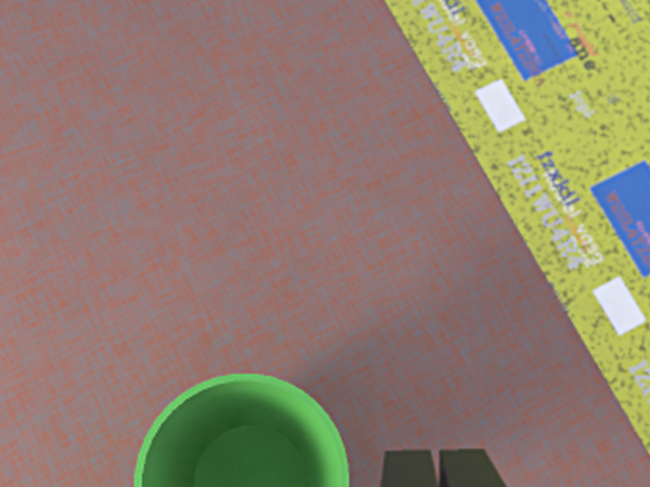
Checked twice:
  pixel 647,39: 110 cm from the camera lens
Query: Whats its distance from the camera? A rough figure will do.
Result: 110 cm.
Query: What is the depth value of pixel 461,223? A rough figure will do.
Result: 41 cm.
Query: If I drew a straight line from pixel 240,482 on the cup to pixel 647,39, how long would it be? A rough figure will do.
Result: 92 cm.
